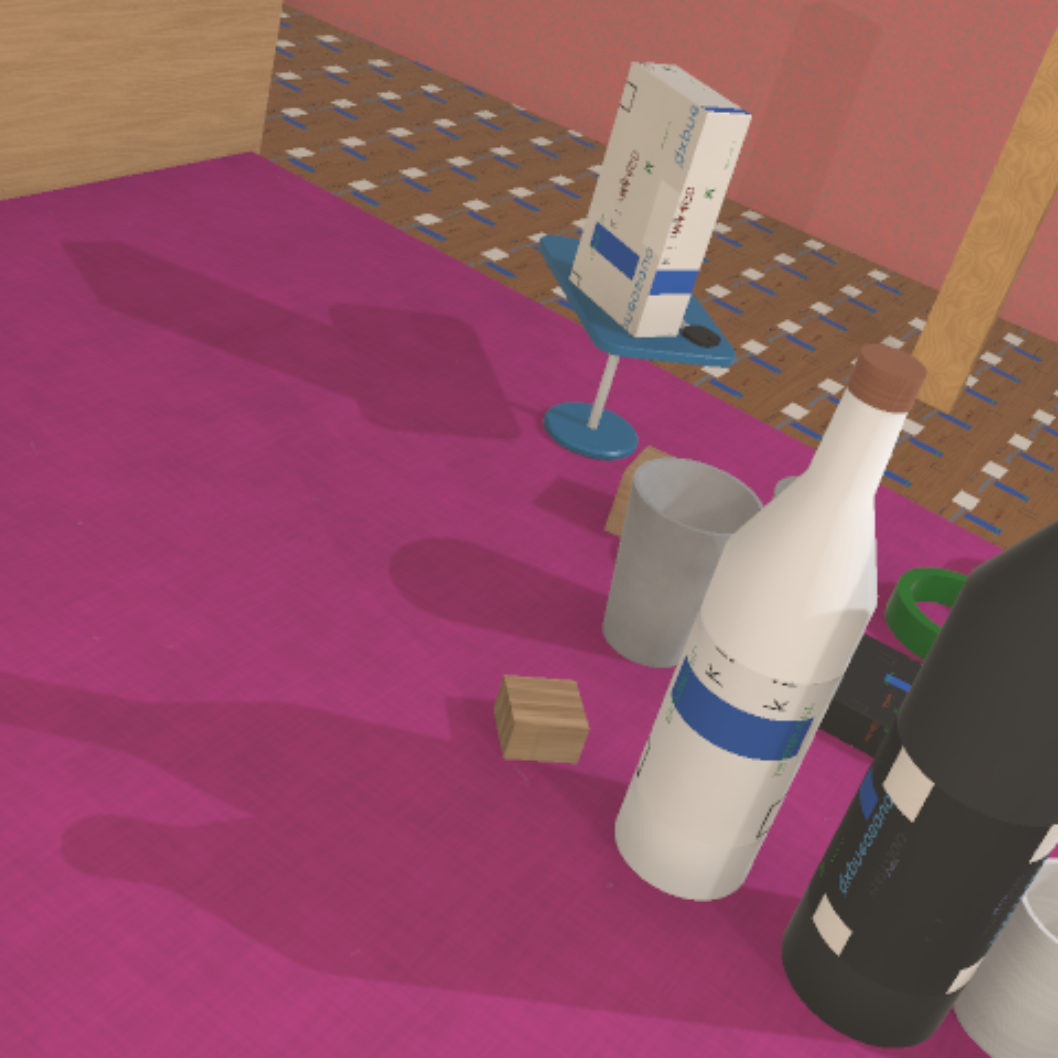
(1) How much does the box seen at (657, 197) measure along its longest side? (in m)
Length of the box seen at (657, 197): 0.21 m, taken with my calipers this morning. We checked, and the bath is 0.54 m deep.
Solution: 0.21 m.
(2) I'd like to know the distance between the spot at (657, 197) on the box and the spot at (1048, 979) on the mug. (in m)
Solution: 0.667 m.
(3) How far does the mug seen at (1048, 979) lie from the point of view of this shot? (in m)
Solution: 0.829 m.
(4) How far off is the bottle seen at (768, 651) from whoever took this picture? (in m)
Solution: 0.804 m.
